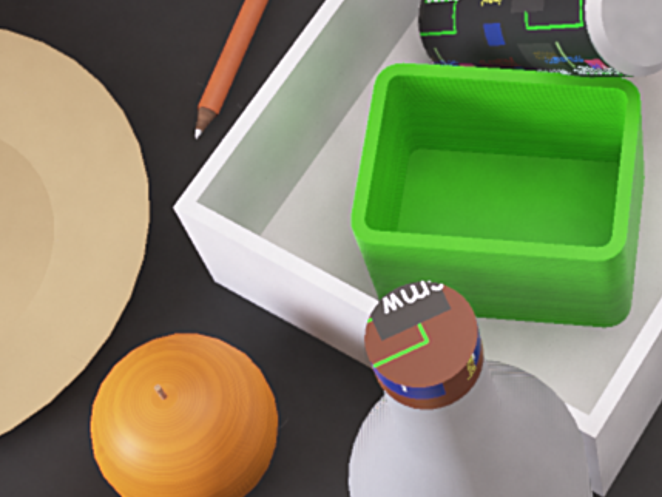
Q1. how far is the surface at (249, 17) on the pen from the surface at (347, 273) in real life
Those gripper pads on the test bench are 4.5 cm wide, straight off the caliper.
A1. ~14.1 cm

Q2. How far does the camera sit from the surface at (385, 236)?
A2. ~76.8 cm

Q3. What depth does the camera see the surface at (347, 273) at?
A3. ~84.2 cm

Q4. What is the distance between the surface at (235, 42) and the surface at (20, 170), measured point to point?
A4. ~11.4 cm

